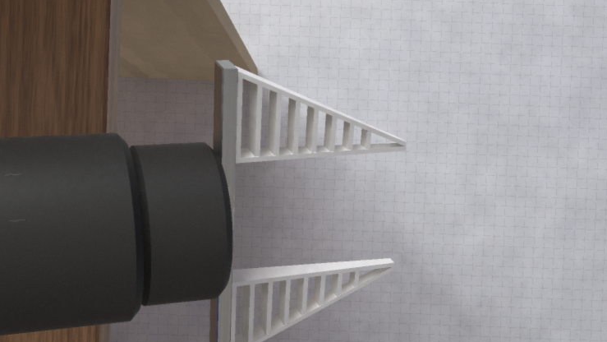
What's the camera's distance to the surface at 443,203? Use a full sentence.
Measured from the camera, the surface at 443,203 is 139.9 centimetres away.

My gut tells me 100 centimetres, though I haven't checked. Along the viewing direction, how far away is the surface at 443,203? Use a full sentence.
The surface at 443,203 sits 139.9 centimetres from the camera.

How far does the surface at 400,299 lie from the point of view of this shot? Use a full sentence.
The range from the camera to the surface at 400,299 is 139.6 centimetres.

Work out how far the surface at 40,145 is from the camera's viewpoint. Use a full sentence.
The surface at 40,145 has a depth from the camera of 33.1 centimetres.

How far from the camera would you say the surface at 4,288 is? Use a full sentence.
Measured from the camera, the surface at 4,288 is 31.2 centimetres away.

